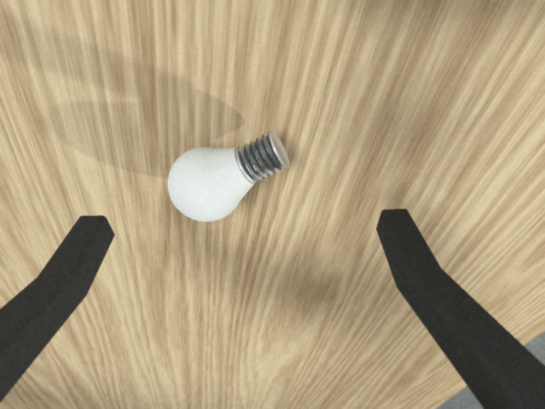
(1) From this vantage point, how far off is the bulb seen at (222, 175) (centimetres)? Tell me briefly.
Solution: It's 12.9 centimetres away.
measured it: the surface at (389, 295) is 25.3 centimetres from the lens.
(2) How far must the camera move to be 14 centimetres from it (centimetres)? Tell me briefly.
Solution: Going by the figure you gave, it's 11.3 centimetres.
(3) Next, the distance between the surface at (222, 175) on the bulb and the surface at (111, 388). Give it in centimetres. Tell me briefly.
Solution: I get 33.9 centimetres.
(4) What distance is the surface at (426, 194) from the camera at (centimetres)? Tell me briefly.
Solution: Depth: 18.7 centimetres.
